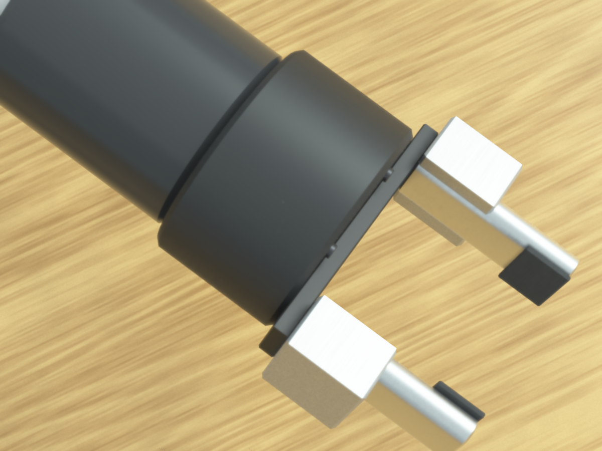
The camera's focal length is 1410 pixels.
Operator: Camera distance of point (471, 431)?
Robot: about 16.6 inches
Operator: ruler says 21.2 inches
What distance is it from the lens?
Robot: 21.2 inches
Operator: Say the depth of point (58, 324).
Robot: about 33.8 inches
